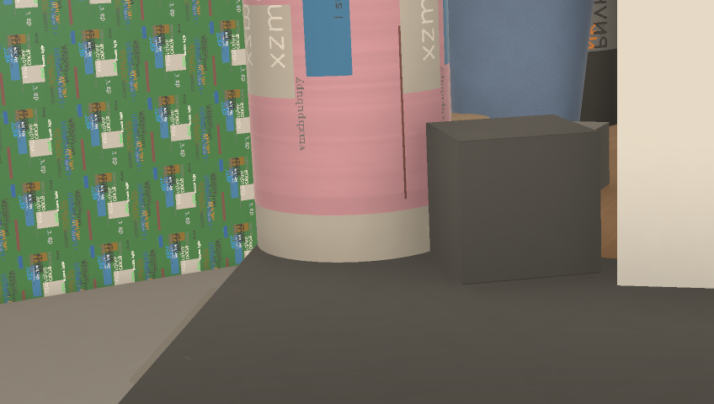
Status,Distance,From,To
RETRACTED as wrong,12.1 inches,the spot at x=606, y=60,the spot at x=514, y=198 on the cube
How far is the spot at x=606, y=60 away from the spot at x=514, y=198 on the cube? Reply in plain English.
Close to 12 inches.
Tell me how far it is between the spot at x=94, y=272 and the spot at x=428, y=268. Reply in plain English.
Around 145.6 inches, point to point.
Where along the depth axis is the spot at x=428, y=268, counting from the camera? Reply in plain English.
It's roughly 14.3 inches from the lens.
